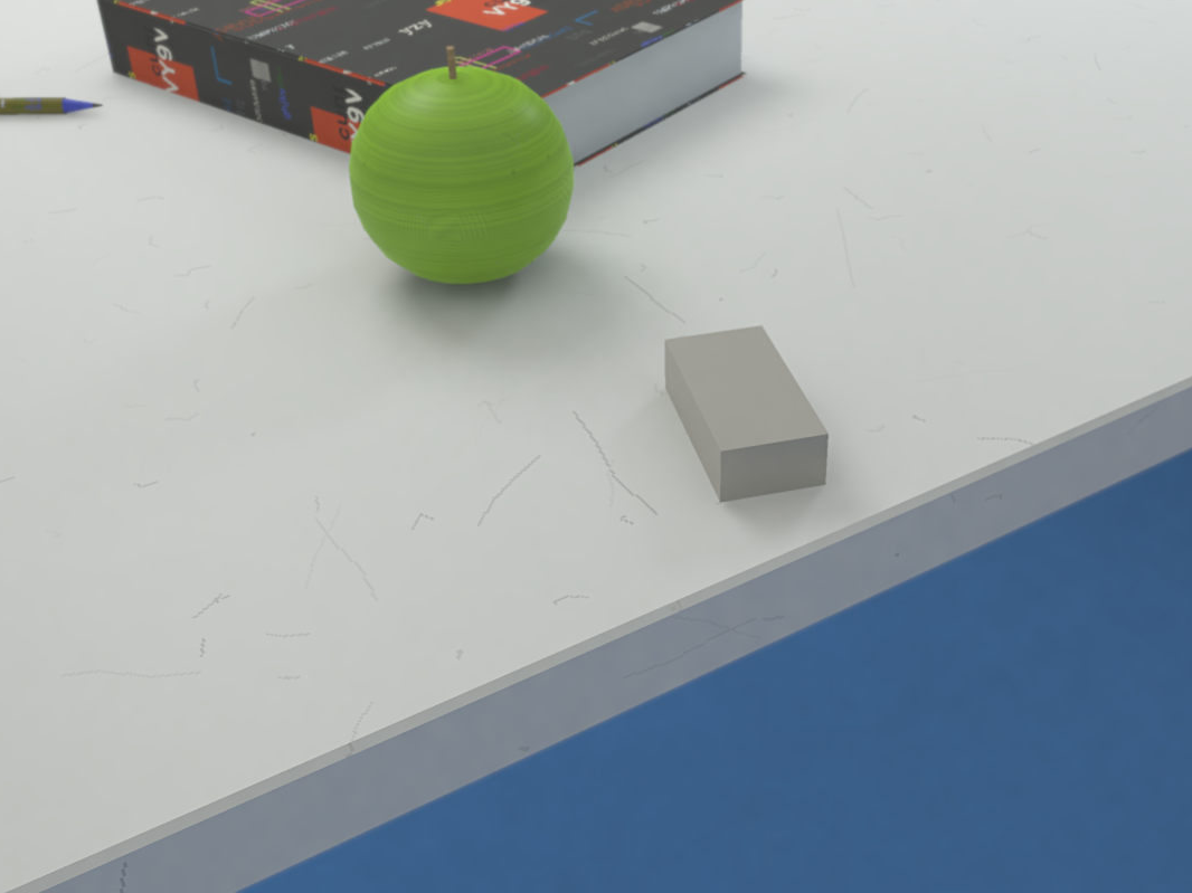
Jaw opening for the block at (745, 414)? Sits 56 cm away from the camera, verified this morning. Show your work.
Distance ≈ 56.0 cm, as given
Edges: (690, 438), (799, 386)
Size in pixels = √((799 - 690)² + (438 - 386)²) = 121 px
Focal length ≈ 1530 px
Actual size = distance · size in pixels / focal length = 56.0 · 121 / 1530 = 4.4 cm
